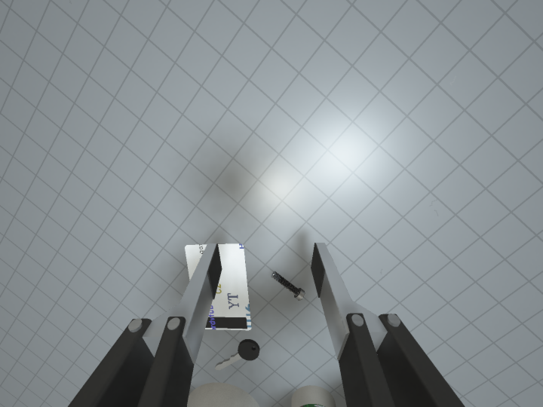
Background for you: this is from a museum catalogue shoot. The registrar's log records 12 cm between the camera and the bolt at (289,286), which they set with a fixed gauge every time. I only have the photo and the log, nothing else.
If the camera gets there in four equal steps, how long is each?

3 cm.

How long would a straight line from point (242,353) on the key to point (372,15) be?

21 cm.

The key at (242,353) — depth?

14 cm.

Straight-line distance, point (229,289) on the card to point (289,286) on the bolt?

4 cm.

